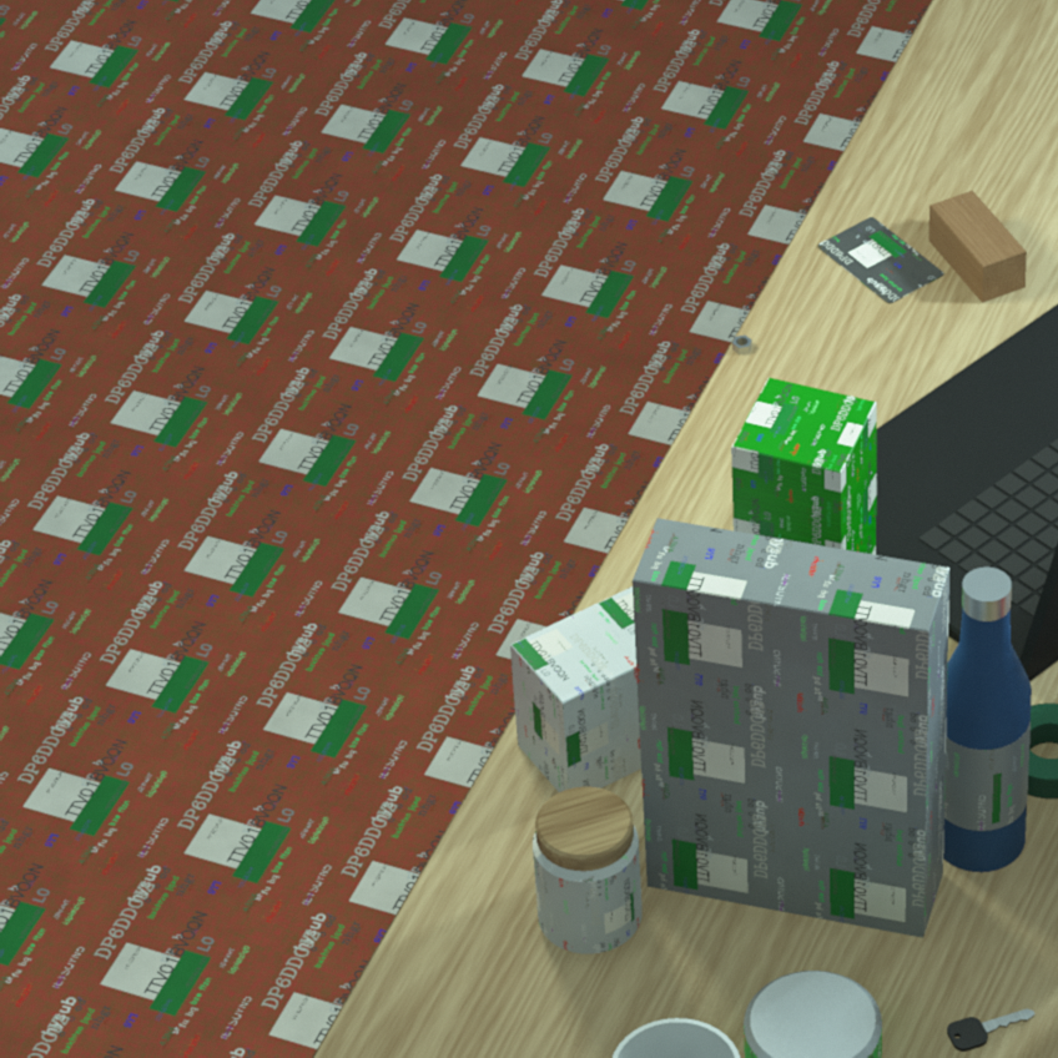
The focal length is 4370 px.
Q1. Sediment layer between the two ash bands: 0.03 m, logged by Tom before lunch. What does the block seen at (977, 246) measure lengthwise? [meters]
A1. It's 0.09 m long.

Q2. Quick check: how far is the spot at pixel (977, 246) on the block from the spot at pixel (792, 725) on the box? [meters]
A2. Around 0.64 m, point to point.

